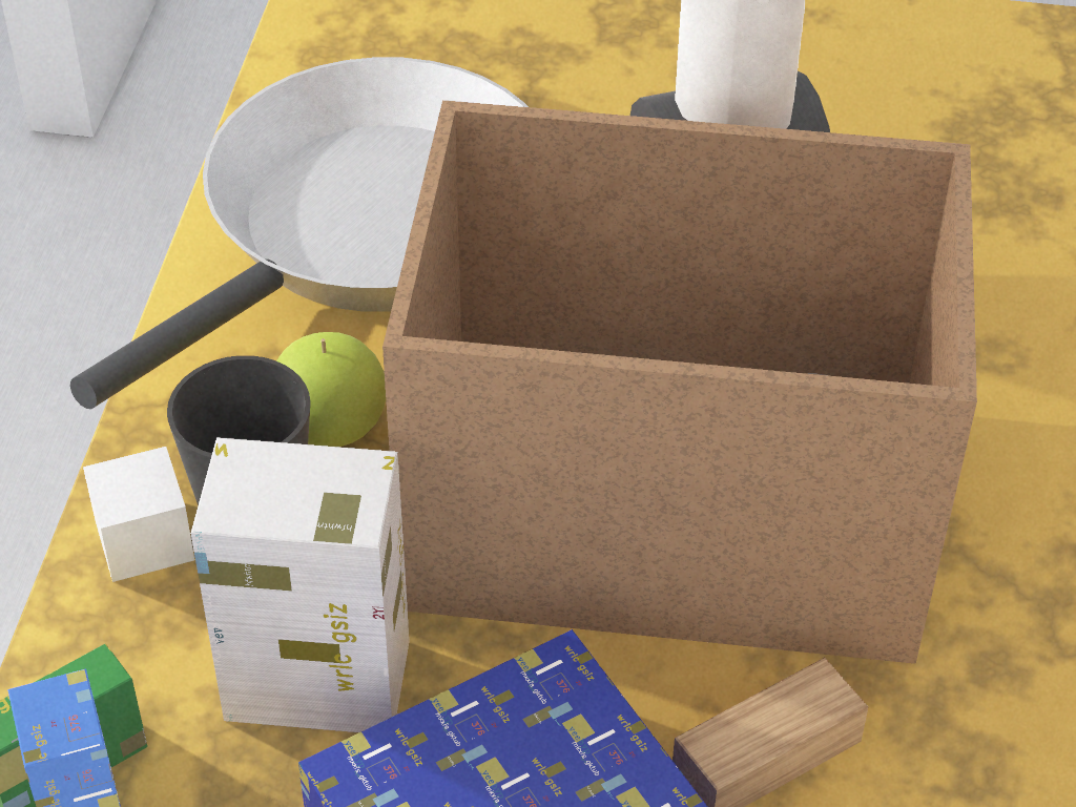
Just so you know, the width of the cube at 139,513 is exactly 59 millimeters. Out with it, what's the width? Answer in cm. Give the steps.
True span = 5.9 cm, as given
There's nothing to calculate: the width is 5.9 cm.
